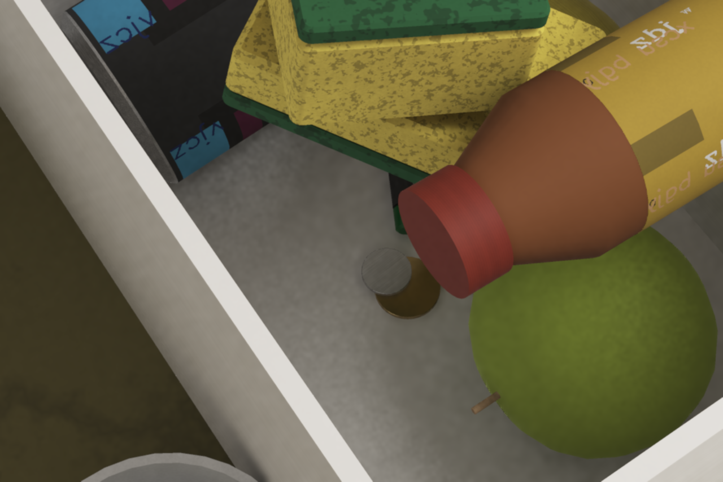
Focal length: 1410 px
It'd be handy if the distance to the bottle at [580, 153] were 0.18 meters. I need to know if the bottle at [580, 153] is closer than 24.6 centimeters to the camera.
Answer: no
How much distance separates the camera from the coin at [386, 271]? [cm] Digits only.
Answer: 52.4
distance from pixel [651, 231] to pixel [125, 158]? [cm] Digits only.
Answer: 21.2
